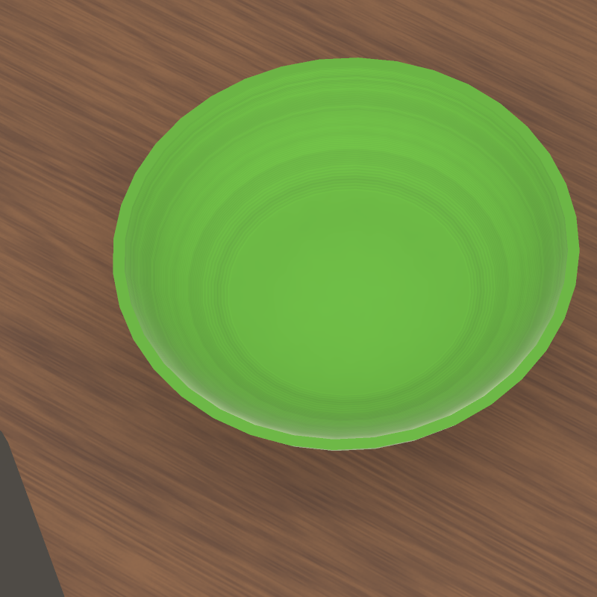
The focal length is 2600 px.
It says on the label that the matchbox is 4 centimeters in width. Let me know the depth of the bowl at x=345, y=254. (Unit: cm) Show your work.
Real size ~ 12.0 cm
Opposite edges: (118, 299), (573, 208)
Size in the image = sqrt((573 - 118)**2 + (299 - 208)**2) = 464 px
Depth = focal length * real size / size in the image = 2600 * 12.0 / 464 = 67.2 cm
